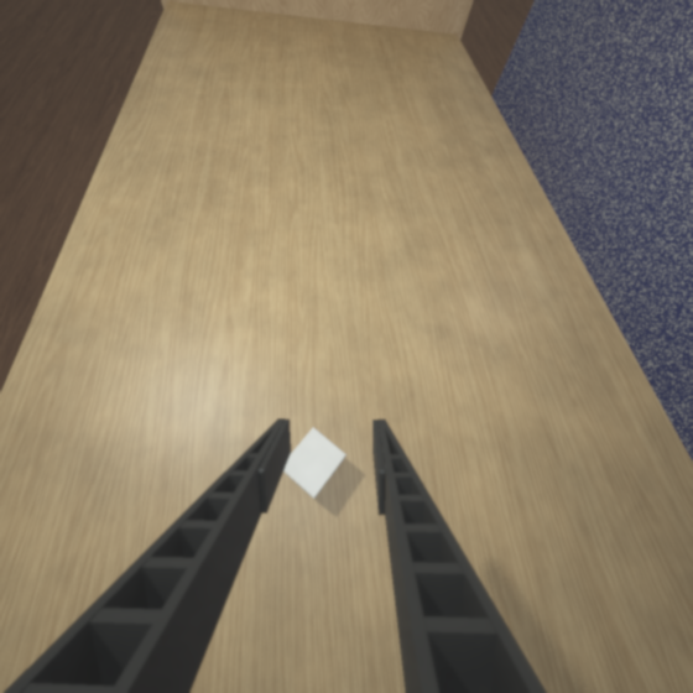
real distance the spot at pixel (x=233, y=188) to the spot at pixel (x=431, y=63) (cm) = 52.2
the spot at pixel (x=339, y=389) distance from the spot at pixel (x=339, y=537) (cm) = 11.7
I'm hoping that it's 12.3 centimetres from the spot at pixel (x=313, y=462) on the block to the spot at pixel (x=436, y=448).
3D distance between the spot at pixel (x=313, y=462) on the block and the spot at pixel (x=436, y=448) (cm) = 11.3
